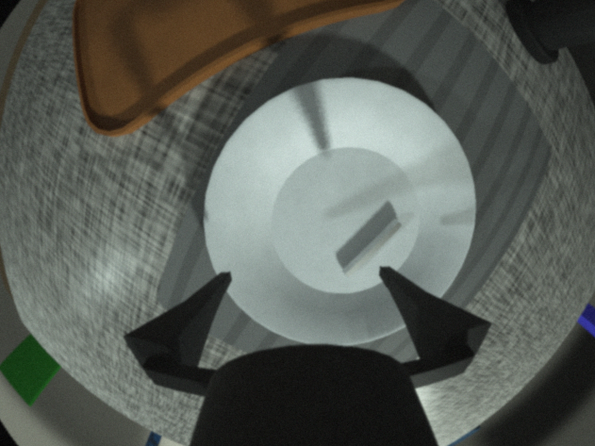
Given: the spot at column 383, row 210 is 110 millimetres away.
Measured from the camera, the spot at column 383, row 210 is 110 millimetres away.
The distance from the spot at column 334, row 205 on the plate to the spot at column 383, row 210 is 26 millimetres.
